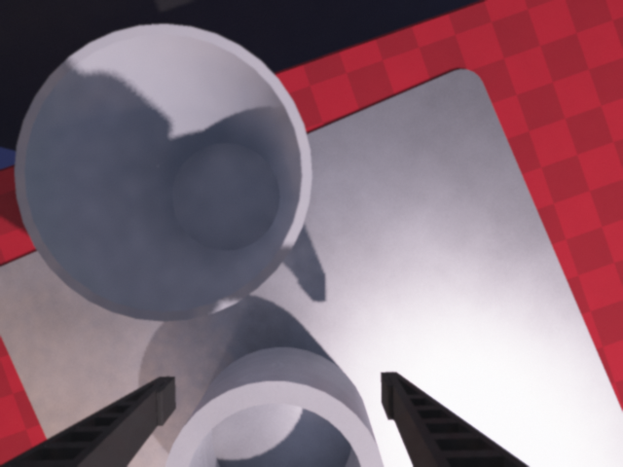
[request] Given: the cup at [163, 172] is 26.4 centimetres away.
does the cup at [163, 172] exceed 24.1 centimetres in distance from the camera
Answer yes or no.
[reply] yes
